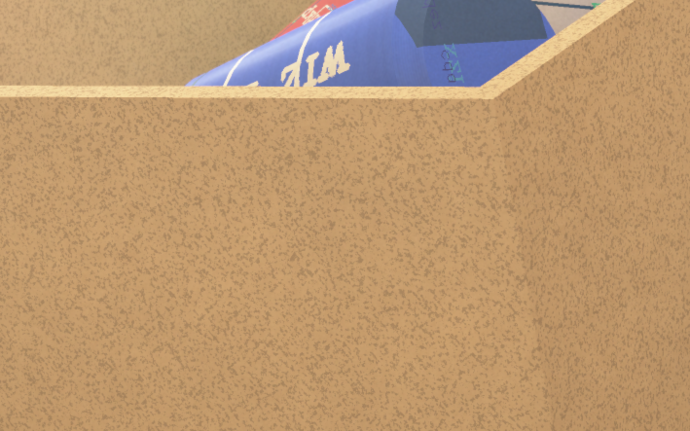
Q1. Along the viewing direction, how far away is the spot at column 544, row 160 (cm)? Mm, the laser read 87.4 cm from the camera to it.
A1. The answer is 87.4 cm.

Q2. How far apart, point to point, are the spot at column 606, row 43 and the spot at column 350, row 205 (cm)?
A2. I get 8.1 cm.

